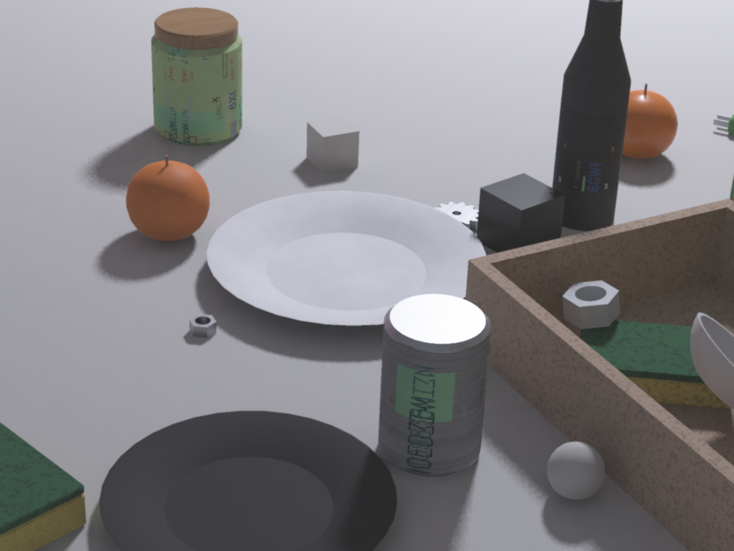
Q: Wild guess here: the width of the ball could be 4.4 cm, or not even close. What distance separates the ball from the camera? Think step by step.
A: Actual span ≈ 3.9 cm
Edge pixels: (547, 471), (604, 471)
Span in the image = 604 − 547 = 57 px
Focal length ≈ 1590 px
Distance from the camera = focal length × actual span ÷ span in the image = 1590 × 3.9 ÷ 57 = 108.8 cm
